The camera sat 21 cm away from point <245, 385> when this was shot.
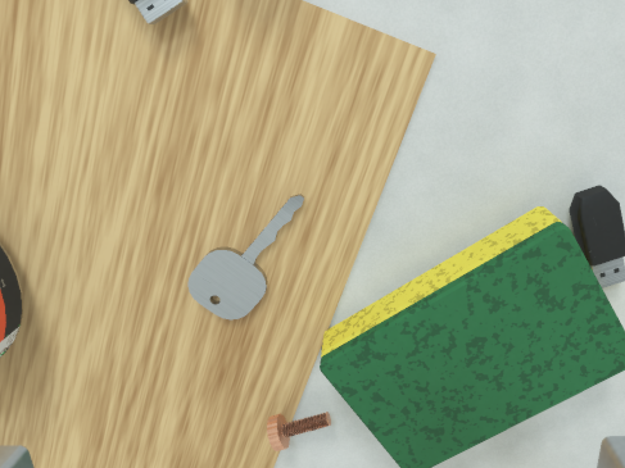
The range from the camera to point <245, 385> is 21 cm.
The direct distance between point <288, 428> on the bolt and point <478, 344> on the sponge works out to 9 cm.
